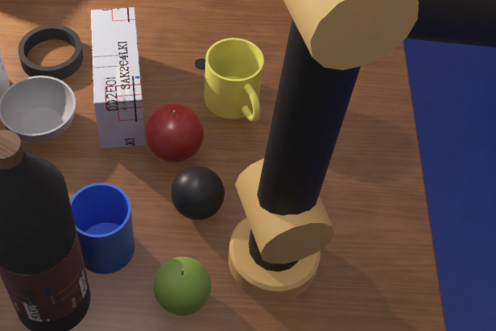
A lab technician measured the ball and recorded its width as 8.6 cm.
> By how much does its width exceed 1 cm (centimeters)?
That comes to 7.6 cm.
